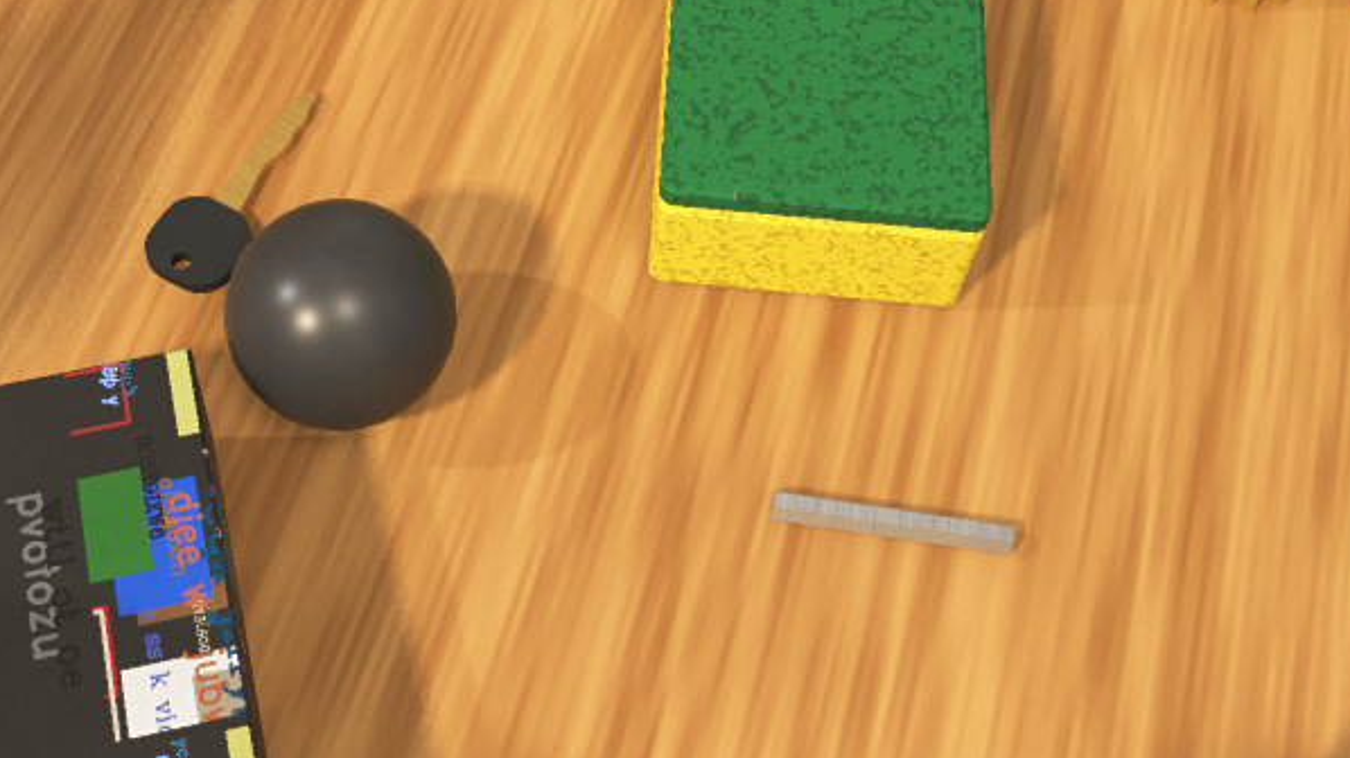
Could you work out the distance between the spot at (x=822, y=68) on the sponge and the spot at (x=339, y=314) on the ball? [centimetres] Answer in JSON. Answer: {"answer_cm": 10.8}
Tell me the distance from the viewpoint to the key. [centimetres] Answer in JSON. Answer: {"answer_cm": 39.8}
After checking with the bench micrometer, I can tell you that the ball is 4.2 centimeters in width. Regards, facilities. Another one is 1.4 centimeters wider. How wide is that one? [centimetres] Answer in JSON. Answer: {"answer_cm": 5.6}
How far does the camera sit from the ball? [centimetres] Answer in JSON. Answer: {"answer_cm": 35.3}
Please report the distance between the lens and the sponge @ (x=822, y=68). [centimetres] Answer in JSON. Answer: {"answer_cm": 39.3}
